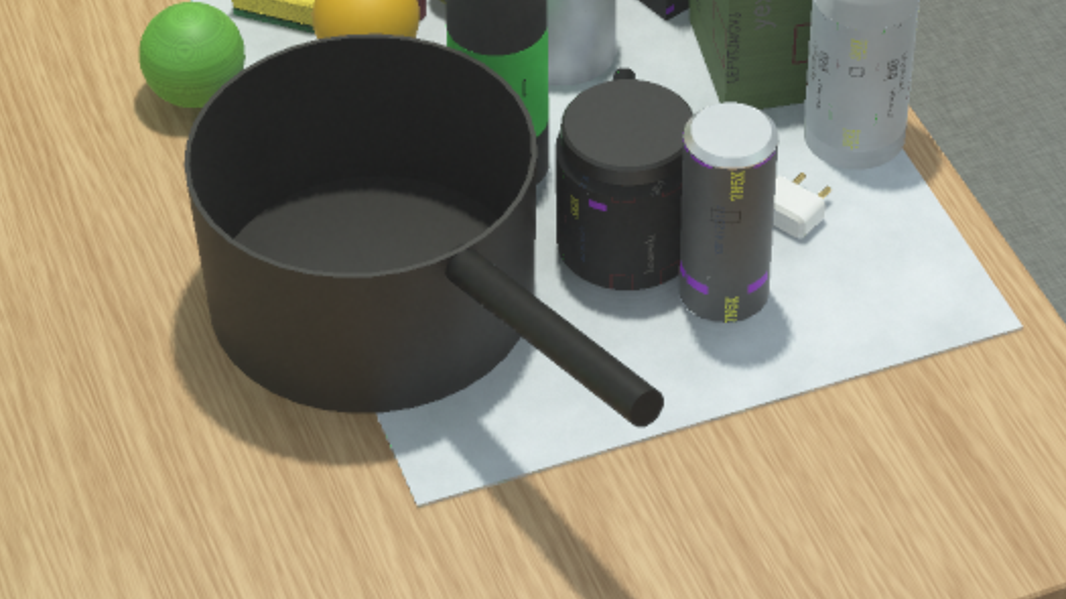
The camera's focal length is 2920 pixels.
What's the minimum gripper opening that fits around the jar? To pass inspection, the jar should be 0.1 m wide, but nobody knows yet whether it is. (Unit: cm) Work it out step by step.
Depth ≈ 168.3 cm
Edge pixels: (556, 178), (682, 189)
Size in the image = √((682 − 556)² + (189 − 178)²) = 126 px
Real size = depth × size in the image / focal length = 168.3 × 126 / 2920 = 7.3 cm
